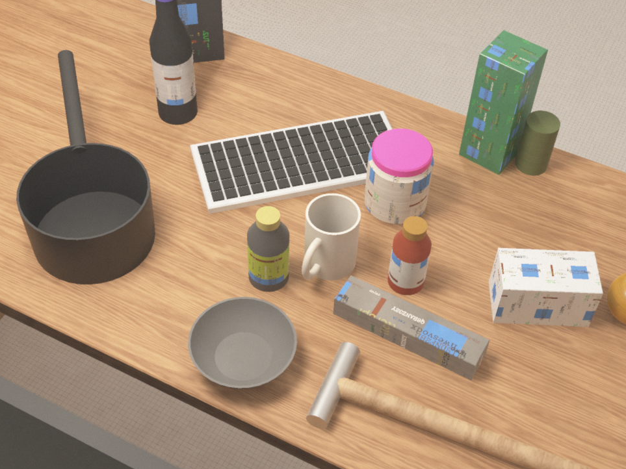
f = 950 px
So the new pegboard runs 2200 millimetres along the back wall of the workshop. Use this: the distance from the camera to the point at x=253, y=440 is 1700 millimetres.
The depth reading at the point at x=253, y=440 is 1700 millimetres.
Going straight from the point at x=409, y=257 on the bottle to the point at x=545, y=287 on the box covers 148 millimetres.
